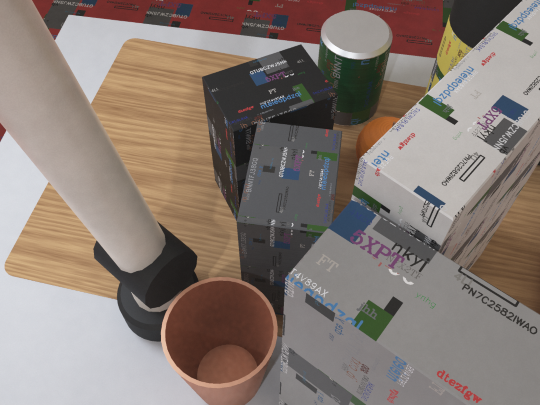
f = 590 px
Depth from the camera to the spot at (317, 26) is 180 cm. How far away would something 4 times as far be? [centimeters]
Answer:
Going by the figure you gave, it's 720 cm.
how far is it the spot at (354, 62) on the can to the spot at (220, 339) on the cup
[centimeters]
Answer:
30.1 cm
